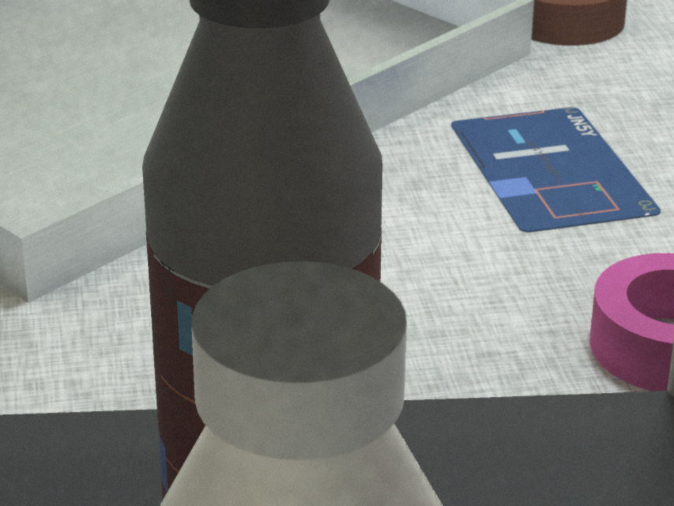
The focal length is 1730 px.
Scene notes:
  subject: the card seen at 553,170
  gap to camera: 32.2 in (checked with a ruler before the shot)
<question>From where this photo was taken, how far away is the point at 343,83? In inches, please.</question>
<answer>18.7 in</answer>
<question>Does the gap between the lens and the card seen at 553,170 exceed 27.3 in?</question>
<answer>Yep</answer>
